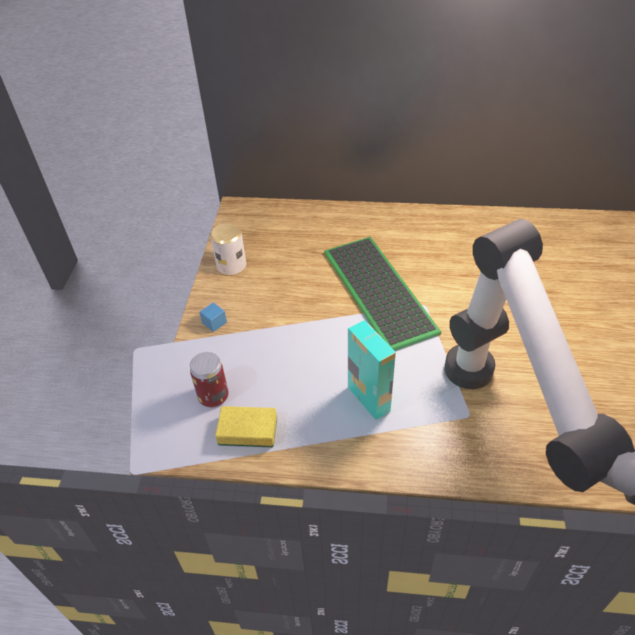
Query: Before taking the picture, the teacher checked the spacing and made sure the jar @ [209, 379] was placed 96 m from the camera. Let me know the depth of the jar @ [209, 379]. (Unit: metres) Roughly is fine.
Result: 96 m can't be right. It looks like about 1.23 m.
